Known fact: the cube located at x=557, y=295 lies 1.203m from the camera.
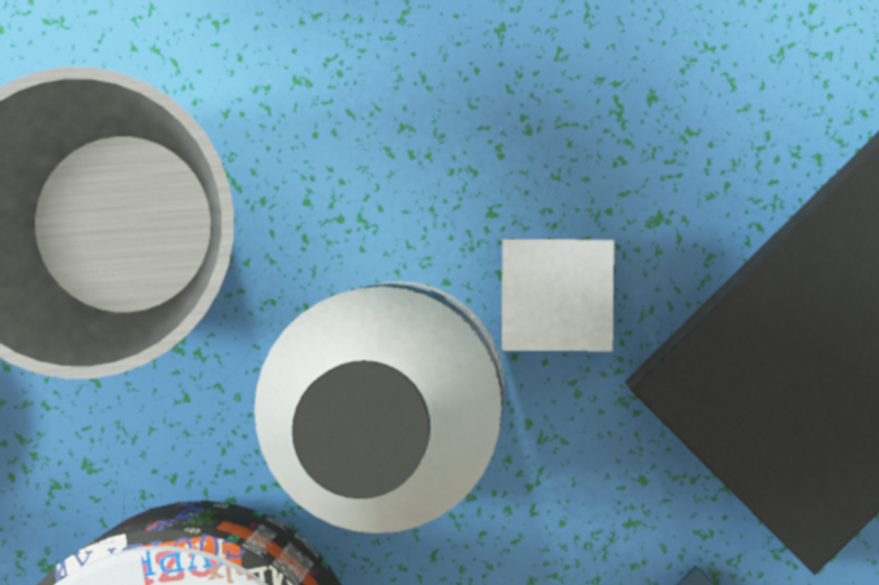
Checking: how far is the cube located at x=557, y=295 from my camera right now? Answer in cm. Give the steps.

Distance from the camera ≈ 120.3 cm (given)
So the depth is 120.3 cm.
